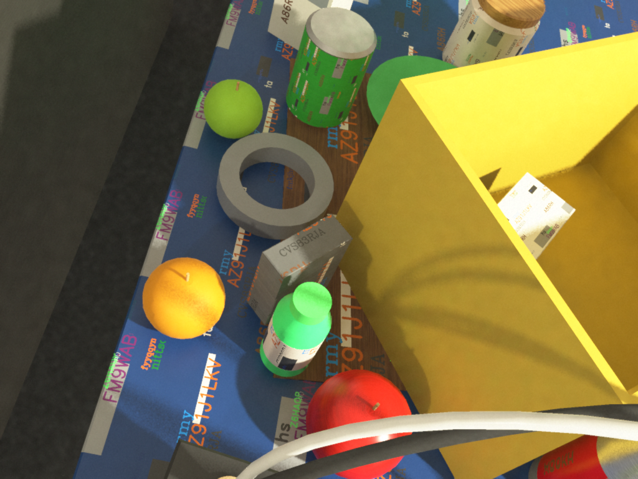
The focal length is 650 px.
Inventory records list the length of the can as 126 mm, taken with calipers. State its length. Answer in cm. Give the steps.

Real size ≈ 12.6 cm (as stated)
Answer: 12.6 cm
